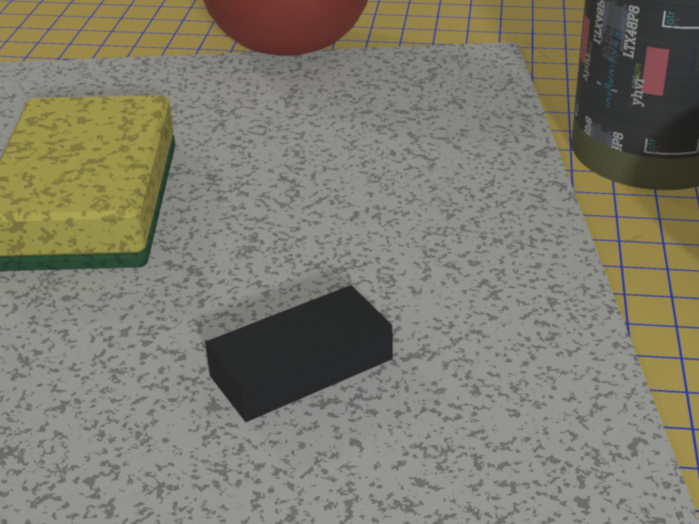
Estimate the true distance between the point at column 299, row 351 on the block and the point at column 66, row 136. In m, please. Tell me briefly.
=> Approximately 0.155 metres.
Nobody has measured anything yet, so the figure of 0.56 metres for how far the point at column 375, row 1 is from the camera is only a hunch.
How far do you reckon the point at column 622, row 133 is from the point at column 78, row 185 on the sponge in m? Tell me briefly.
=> approx 0.211 metres
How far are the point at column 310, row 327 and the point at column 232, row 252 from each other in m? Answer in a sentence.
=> I'd say 0.072 metres.
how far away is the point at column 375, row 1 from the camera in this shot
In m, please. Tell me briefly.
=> 0.616 metres, roughly.
